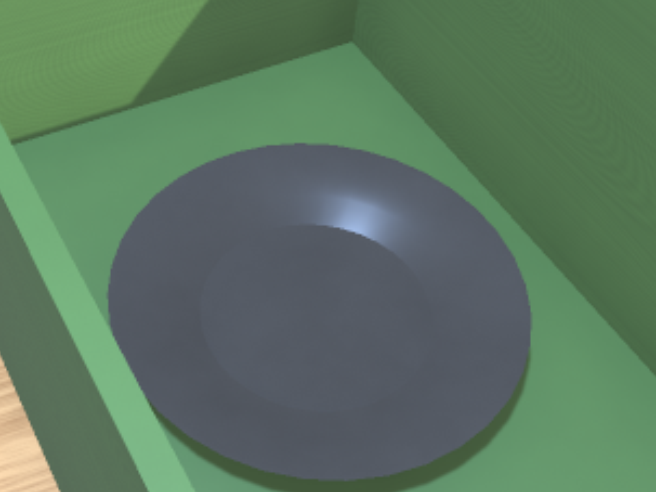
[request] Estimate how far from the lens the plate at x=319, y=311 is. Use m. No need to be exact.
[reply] 0.46 m.
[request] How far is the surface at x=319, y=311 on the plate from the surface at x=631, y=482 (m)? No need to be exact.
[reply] 0.15 m.
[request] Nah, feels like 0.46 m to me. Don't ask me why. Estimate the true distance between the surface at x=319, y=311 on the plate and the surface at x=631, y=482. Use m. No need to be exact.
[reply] 0.15 m.
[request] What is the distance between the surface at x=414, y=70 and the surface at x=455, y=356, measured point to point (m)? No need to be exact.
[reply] 0.17 m.
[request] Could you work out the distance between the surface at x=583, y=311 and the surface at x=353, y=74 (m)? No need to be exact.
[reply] 0.19 m.
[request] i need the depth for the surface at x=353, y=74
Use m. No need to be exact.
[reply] 0.58 m.
